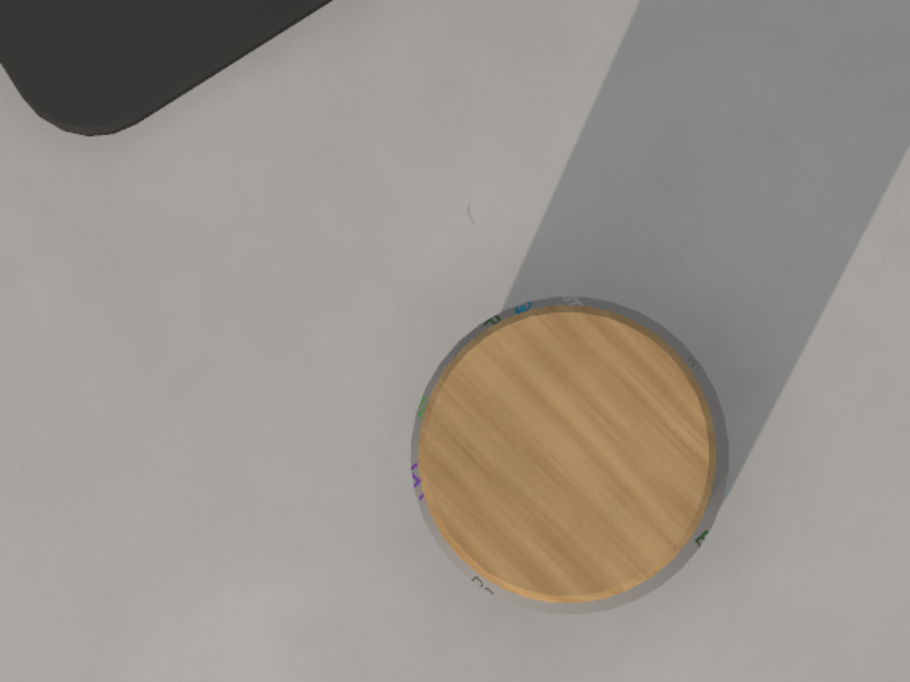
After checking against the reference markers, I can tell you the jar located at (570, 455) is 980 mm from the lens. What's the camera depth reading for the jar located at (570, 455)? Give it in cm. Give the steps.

Distance = 98.0 cm (from the question)
Answer: 98.0 cm
